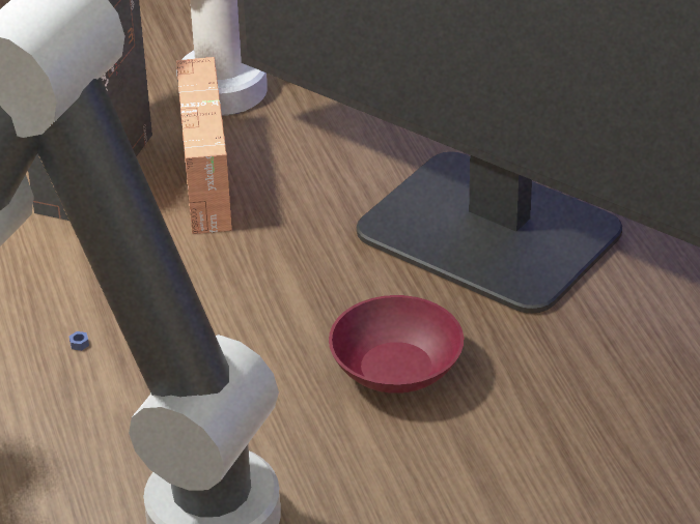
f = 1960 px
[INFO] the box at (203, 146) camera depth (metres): 1.86
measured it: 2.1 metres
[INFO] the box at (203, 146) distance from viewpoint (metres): 2.1
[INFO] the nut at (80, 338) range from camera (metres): 2.02
